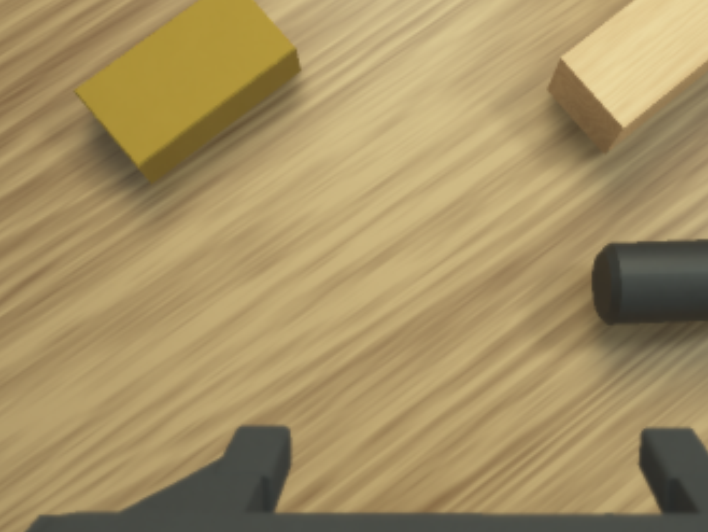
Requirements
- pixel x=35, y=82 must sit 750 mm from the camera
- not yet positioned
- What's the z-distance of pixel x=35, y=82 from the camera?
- Approx. 292 mm
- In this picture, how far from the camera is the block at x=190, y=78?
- Approx. 272 mm
